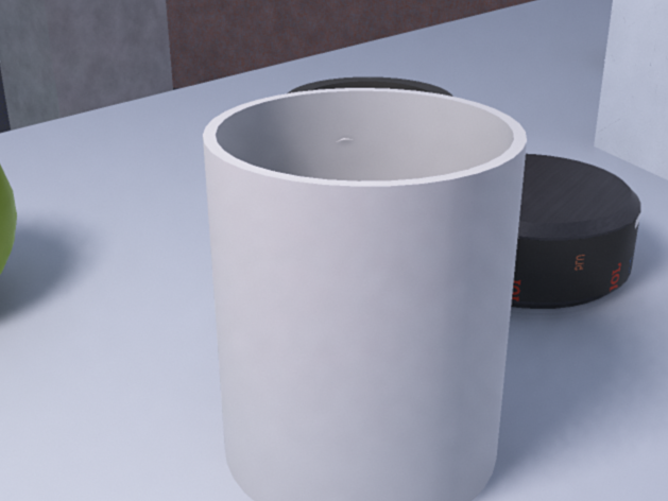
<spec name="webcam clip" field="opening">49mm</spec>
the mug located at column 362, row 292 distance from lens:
190mm.
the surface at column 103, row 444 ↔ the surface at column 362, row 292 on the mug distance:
108mm.
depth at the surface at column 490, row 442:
231mm.
